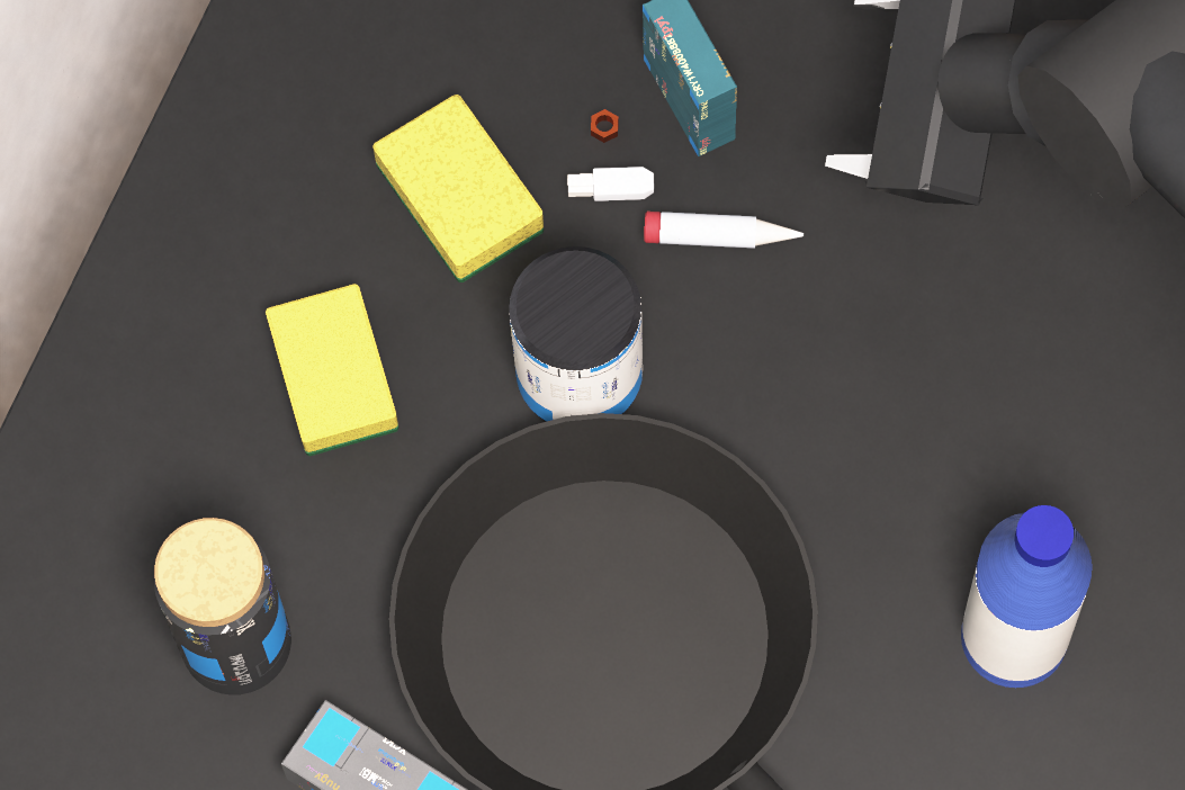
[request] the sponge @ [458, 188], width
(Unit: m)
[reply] 0.06
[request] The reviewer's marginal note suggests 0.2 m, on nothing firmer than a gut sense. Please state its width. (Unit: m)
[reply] 0.06
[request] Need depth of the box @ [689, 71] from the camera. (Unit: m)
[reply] 2.25
